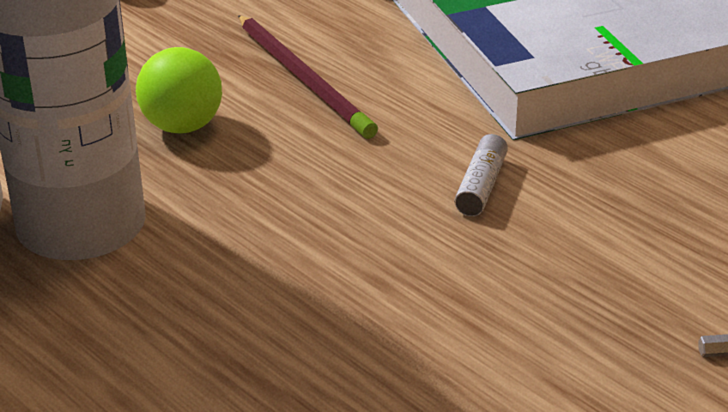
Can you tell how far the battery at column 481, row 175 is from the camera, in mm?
688 mm.
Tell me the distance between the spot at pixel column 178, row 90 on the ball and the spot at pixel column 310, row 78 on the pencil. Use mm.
83 mm.
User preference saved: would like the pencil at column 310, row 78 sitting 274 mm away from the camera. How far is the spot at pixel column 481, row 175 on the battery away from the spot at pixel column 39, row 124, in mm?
204 mm.
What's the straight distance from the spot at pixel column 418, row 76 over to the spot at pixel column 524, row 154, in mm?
90 mm.
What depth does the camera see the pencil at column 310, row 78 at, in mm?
771 mm.
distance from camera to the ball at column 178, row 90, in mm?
715 mm.
